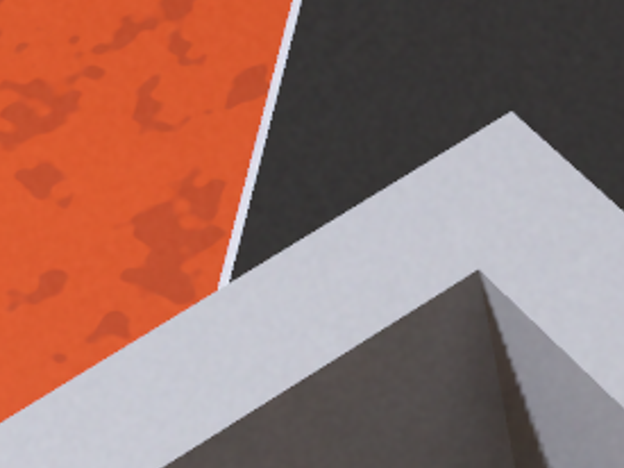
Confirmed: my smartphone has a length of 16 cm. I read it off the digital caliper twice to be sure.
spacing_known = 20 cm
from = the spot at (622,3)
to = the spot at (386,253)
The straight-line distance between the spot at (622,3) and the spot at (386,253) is 20 cm.
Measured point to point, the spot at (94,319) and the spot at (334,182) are 3.2 cm apart.
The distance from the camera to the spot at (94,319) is 36.4 cm.
